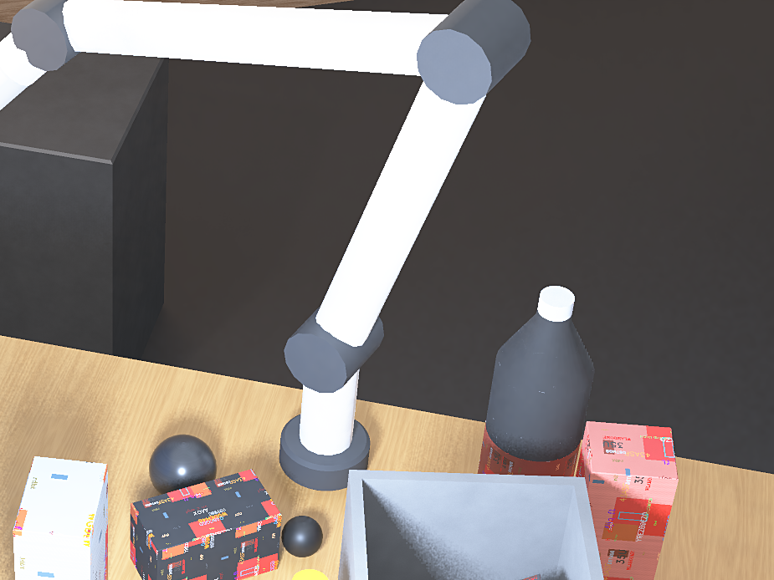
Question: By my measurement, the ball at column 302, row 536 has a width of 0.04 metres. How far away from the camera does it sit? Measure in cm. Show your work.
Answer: True size = 4.0 cm (given)
Edge pixels: (281, 536), (322, 536)
Apparent size = 322 - 281 = 41 px
Focal length ≈ 1990 px
Depth = focal length * true size / apparent size = 1990 * 4.0 / 41 = 194.1 cm
